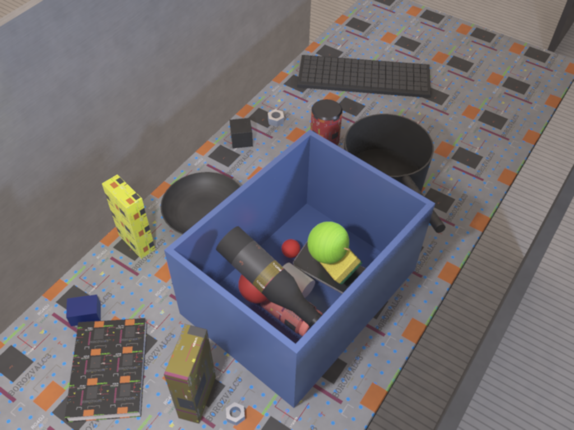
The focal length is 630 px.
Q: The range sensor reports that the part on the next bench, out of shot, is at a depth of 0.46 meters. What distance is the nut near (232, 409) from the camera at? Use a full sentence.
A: The distance from the camera to the nut near (232, 409) is 1.13 meters.
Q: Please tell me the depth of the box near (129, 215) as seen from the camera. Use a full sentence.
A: The camera sees the box near (129, 215) at a depth of 1.23 meters.
